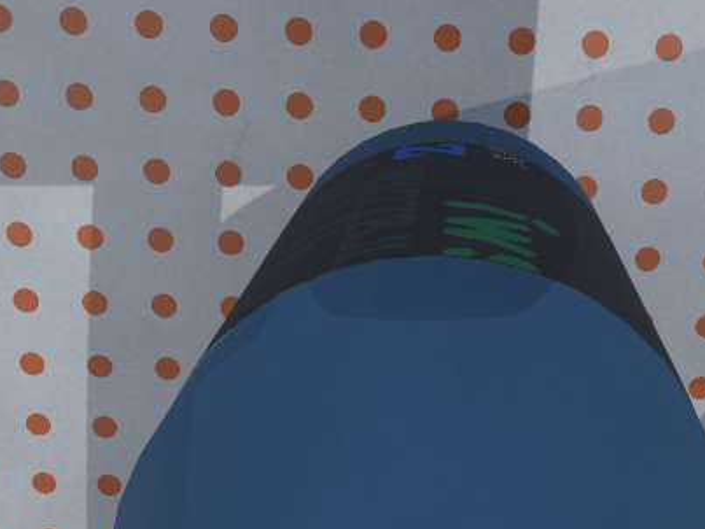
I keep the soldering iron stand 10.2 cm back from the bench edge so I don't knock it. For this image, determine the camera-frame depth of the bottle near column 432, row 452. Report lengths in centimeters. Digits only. 5.3
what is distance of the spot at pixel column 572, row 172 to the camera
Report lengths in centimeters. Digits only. 12.6
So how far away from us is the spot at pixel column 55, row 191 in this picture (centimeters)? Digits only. 13.4
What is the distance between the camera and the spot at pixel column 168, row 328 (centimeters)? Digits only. 13.9
